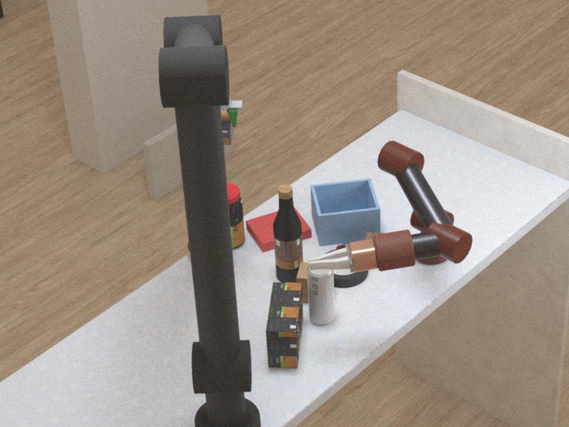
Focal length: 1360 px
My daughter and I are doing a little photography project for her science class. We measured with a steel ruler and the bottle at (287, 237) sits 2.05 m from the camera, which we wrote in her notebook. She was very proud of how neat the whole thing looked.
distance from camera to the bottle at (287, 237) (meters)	2.05
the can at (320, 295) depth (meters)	1.99
